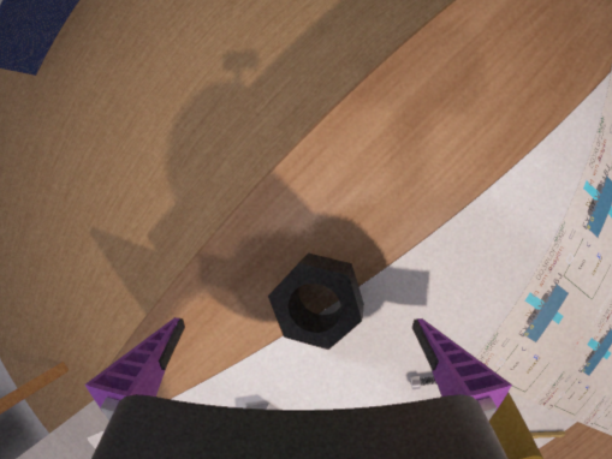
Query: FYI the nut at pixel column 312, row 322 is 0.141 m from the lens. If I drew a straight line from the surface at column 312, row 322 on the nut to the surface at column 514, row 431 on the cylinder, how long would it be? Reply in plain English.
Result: Straight-line distance, the surface at column 312, row 322 on the nut to the surface at column 514, row 431 on the cylinder: 0.124 m.
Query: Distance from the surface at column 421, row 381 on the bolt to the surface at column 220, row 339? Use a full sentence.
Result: A string stretched from the surface at column 421, row 381 on the bolt to the surface at column 220, row 339 would measure 0.12 m.
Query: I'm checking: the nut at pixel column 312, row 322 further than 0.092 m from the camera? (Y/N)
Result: Y.
